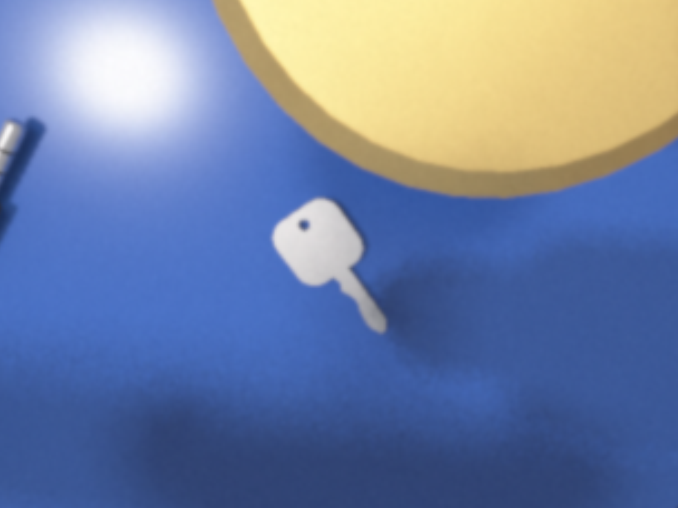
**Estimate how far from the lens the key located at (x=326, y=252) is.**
18.7 cm

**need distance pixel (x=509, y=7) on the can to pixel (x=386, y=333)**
14.2 cm

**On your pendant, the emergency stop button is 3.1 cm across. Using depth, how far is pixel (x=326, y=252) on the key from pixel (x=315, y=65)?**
12 cm

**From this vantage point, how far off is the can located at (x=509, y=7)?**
6.5 cm

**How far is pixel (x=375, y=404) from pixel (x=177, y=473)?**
8.3 cm

